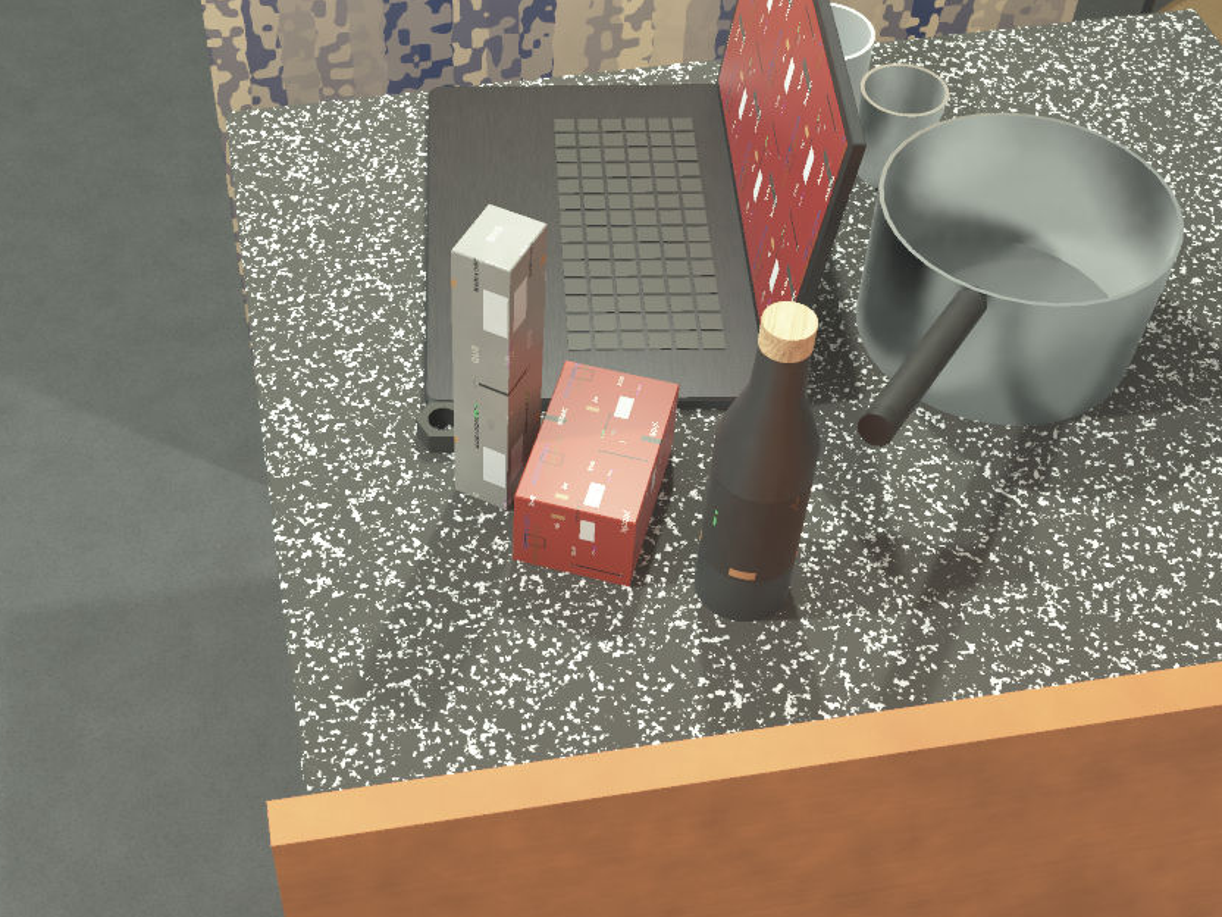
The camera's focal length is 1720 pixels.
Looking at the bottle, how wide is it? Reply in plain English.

The span of the bottle from edge to edge is 5.8 cm.

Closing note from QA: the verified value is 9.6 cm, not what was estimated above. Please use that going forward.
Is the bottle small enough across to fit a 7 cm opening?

no

